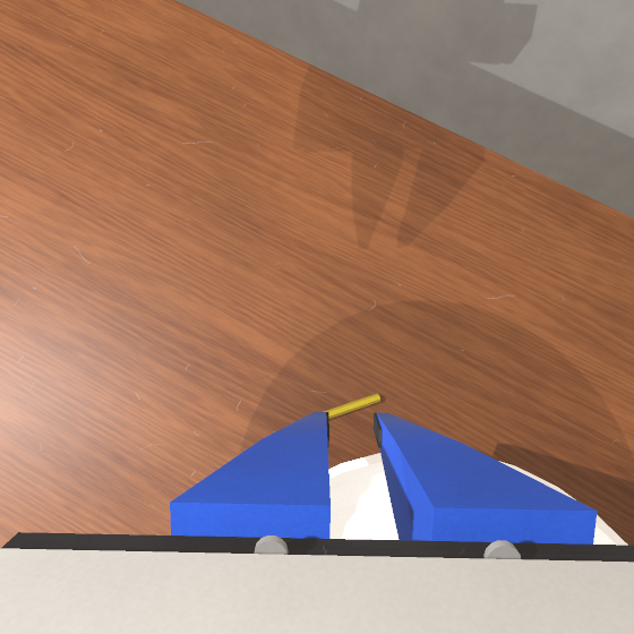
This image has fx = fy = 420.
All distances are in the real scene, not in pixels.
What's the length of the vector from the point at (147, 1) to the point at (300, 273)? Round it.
21 cm
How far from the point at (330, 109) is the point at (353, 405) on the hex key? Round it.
18 cm
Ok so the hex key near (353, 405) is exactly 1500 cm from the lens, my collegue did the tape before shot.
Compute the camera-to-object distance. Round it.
It looks closer to 20 cm, so I'd double-check that 1500 cm.
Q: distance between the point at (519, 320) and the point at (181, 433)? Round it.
18 cm
